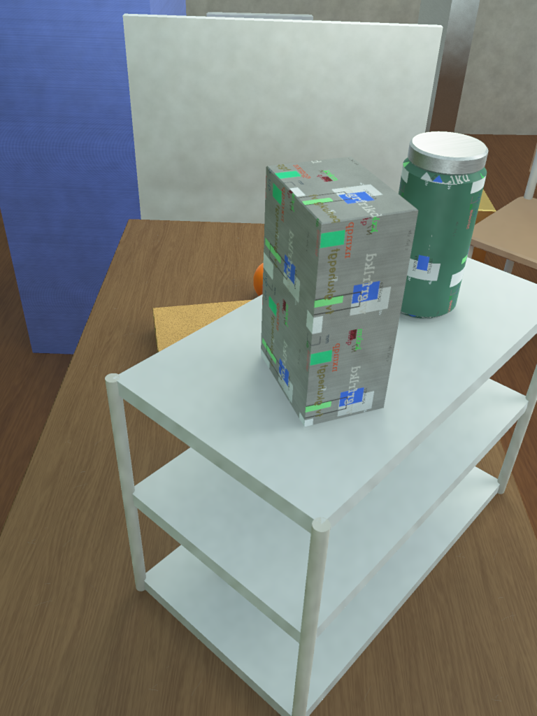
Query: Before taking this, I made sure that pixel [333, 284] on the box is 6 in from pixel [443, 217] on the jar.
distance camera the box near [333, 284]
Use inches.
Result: 15
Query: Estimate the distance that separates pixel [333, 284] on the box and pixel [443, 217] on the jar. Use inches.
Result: 6
